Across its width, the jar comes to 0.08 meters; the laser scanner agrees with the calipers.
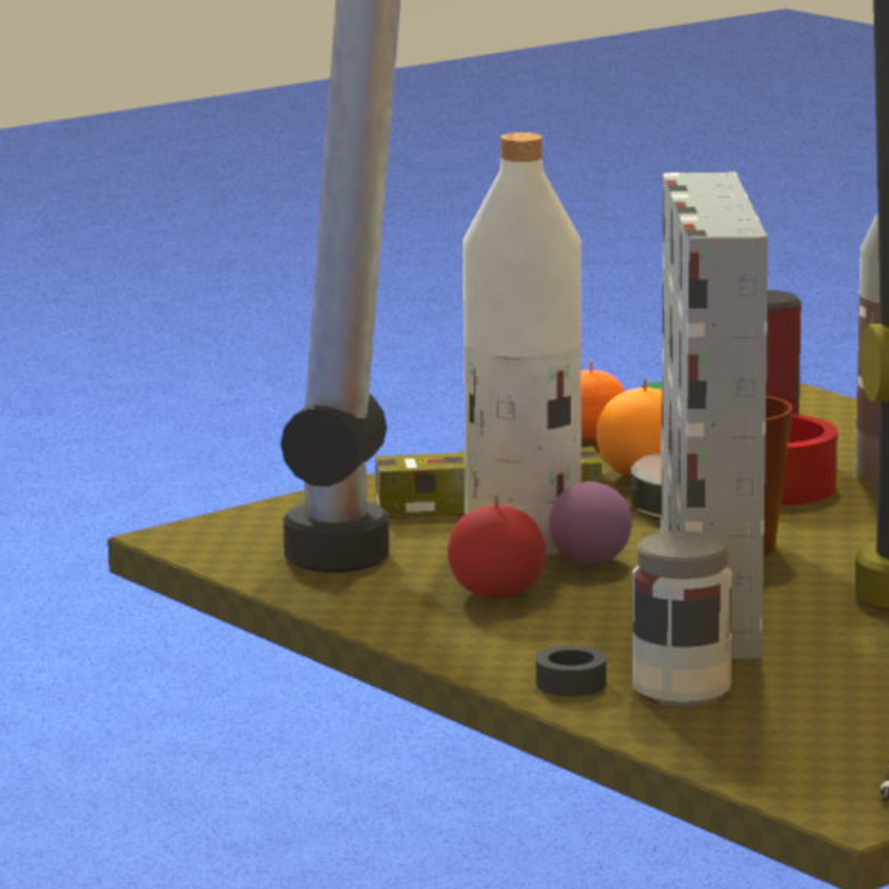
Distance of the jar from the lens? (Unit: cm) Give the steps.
True size = 8.0 cm (given)
Opposite edges: (633, 618), (730, 618)
Size in pixels = 730 - 633 = 97 px
Focal length ≈ 3520 px
Distance from the camera = focal length × true size / size in pixels = 3520 × 8.0 / 97 = 290.3 cm
